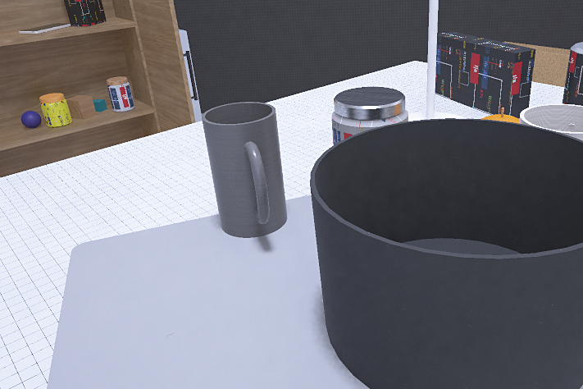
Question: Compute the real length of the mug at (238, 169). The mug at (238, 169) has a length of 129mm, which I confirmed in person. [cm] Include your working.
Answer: Real size = 12.9 cm (from the question)
No estimate is needed, so the answer is 12.9 cm.
